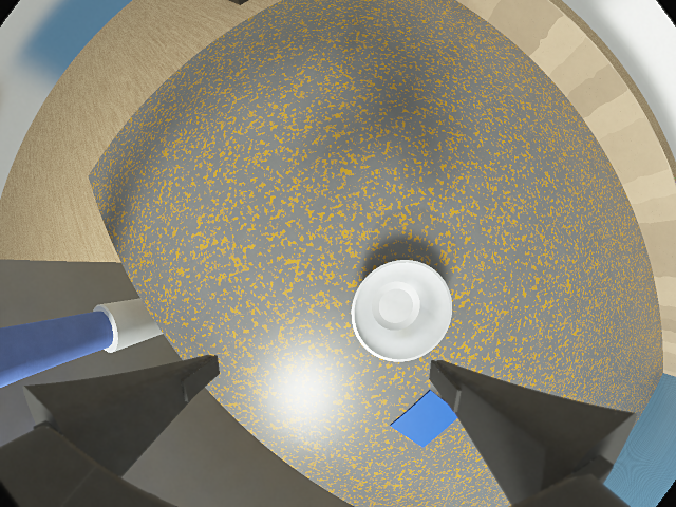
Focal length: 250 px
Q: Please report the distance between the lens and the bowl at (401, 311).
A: Estimated at 31 cm.
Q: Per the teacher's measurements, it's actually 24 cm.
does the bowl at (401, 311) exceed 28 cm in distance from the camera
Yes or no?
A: No
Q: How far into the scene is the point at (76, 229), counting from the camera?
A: It's 84 cm away.
